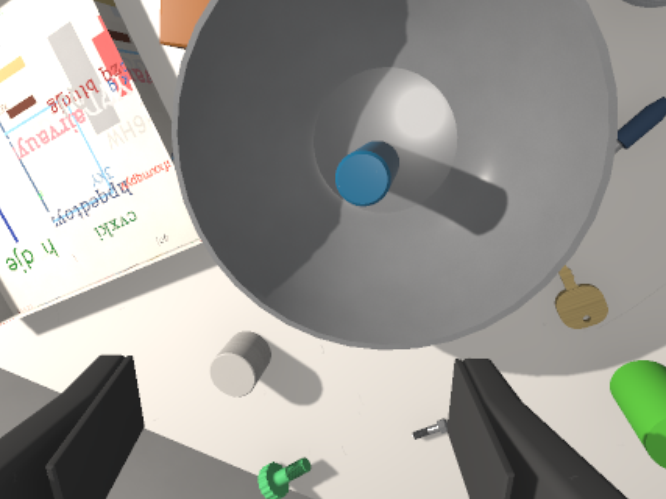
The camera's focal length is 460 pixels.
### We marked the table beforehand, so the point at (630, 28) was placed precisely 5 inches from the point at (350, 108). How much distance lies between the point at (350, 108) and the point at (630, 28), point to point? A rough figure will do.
The stated value is 5 inches.

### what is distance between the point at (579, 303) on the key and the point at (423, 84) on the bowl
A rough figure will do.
5 inches

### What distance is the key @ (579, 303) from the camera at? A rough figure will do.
The camera is 9 inches from the key @ (579, 303).

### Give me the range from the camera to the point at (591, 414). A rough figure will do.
10 inches.

